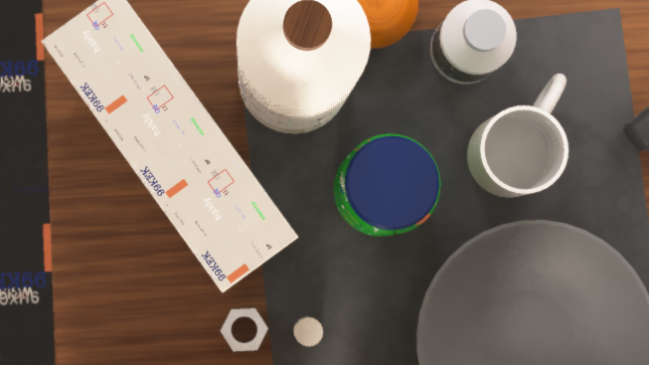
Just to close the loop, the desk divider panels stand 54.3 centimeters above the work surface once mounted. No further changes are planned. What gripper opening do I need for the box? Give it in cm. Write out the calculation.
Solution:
Distance ≈ 106.9 cm
Endpoints: (132, 166), (207, 111)
Span in pixels = √((207 − 132)² + (166 − 111)²) = 93 px
Focal length ≈ 1700 px
Physical span = distance × span in pixels ÷ focal length = 106.9 × 93 ÷ 1700 = 5.8 cm
